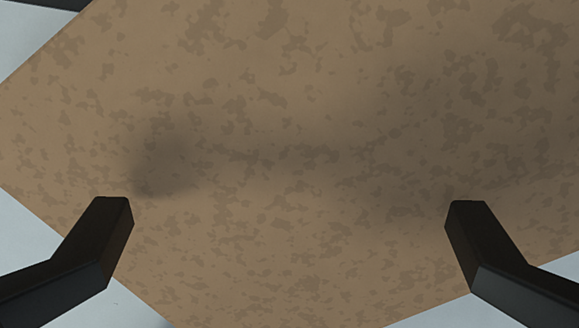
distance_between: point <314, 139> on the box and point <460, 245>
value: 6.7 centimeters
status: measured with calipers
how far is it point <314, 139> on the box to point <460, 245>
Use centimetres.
6.7 centimeters
